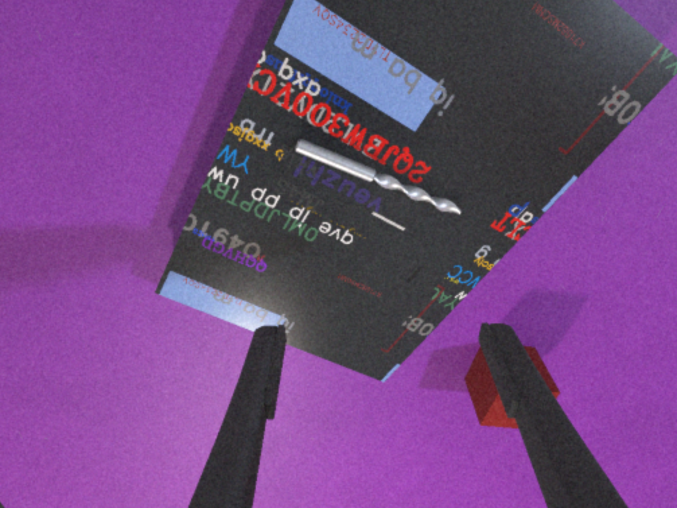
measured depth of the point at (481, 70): 6 inches
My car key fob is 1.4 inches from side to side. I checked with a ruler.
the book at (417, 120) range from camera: 6 inches
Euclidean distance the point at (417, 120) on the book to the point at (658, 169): 5 inches
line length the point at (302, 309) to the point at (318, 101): 4 inches
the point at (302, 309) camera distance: 8 inches
